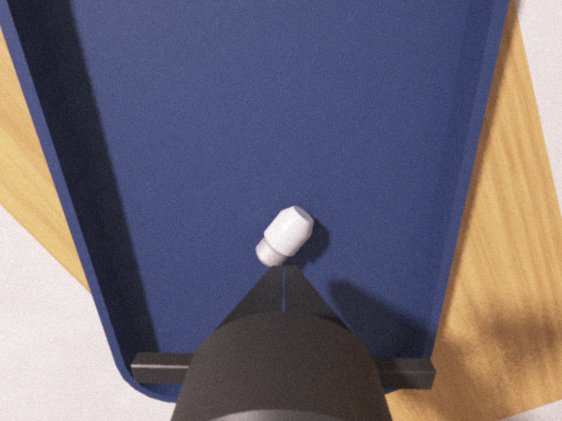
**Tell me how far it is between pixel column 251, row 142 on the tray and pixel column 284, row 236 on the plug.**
55mm

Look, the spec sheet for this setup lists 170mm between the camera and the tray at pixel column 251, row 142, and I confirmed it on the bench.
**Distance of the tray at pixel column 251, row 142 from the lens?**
170mm

